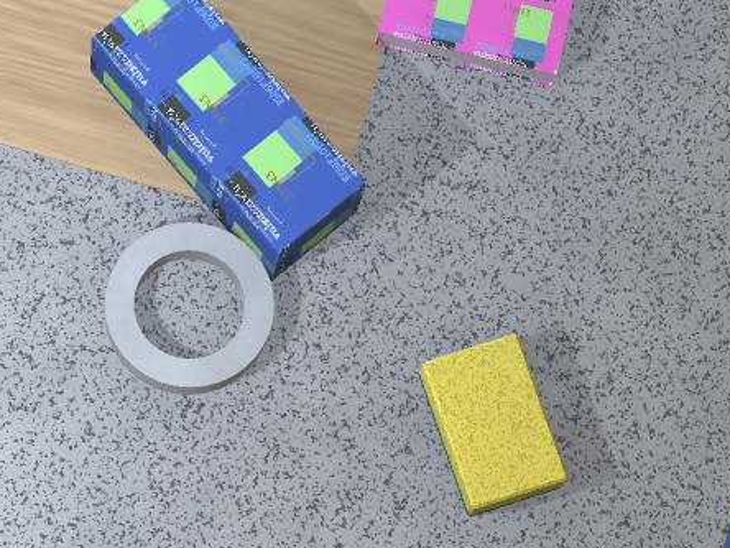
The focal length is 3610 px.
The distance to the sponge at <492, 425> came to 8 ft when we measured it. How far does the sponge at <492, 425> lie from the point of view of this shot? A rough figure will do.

8 ft

